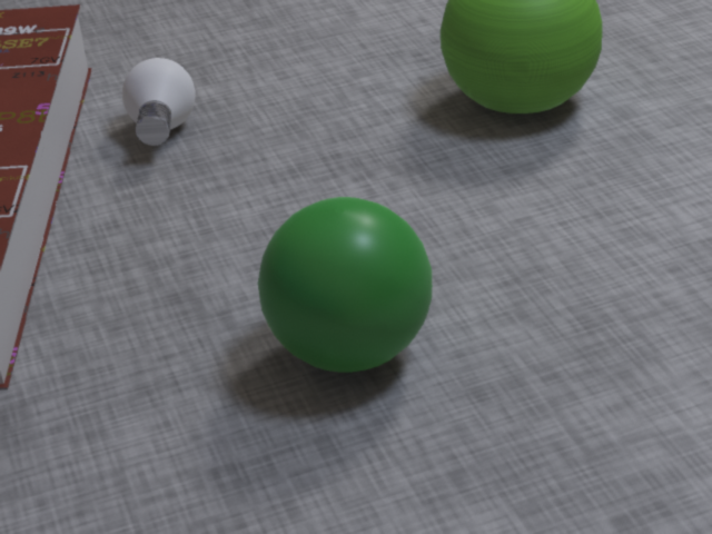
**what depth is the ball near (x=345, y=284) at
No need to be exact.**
The camera is 17 inches from the ball near (x=345, y=284).

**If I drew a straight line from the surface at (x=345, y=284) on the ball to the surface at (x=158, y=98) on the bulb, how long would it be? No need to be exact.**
Straight line: 7 inches.

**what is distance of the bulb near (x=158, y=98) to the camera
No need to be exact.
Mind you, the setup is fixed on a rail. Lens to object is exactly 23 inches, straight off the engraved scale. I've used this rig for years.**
23 inches from the camera.

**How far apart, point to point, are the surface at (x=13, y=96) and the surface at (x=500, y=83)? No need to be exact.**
8 inches

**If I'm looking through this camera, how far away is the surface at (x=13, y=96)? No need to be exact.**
That's 22 inches.

